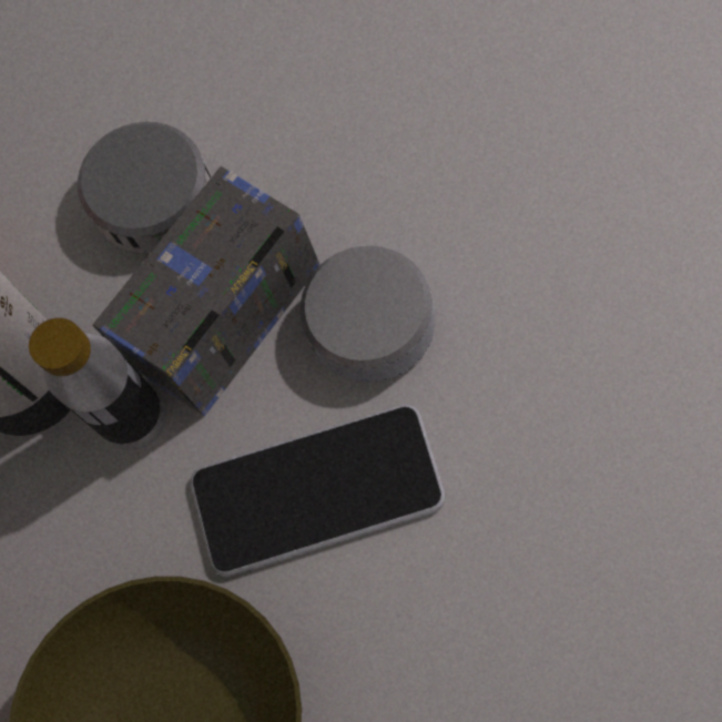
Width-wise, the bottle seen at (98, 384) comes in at 4.2 centimetres.
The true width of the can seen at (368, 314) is 8.4 centimetres.
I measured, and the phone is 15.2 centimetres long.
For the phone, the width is 7.3 centimetres.
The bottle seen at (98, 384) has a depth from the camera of 73.3 centimetres.
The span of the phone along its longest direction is 15.2 centimetres.
